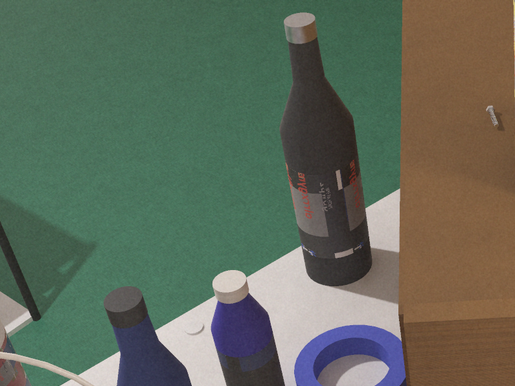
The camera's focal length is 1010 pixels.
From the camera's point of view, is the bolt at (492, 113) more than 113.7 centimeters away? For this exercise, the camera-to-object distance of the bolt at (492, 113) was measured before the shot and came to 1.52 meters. yes
